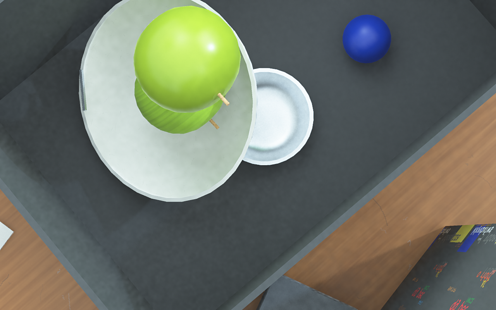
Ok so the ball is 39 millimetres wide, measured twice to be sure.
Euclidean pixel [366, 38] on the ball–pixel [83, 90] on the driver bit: 233 millimetres.
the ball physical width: 39 millimetres.
